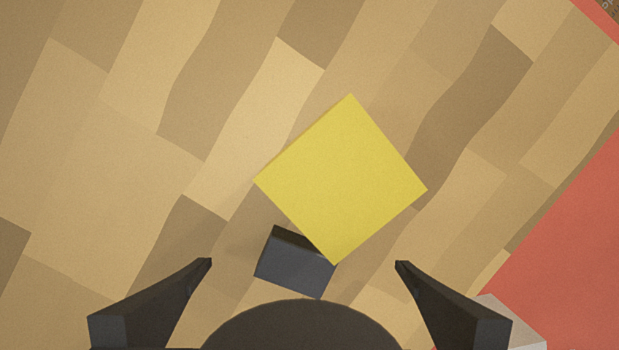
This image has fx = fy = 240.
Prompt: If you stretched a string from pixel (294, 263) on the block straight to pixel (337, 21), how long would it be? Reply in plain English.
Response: approx 12.8 centimeters

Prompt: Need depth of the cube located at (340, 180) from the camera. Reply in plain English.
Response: Estimated at 9.1 centimeters.

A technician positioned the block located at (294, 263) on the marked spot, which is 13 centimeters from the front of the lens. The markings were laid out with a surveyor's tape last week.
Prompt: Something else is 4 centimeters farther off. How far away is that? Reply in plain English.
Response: That would be 17 centimeters.

